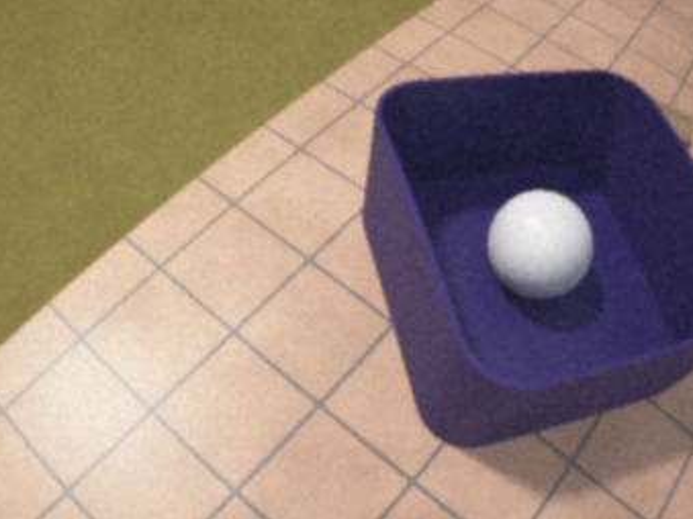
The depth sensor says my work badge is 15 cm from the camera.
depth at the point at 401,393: 29 cm.
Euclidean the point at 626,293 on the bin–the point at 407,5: 93 cm.
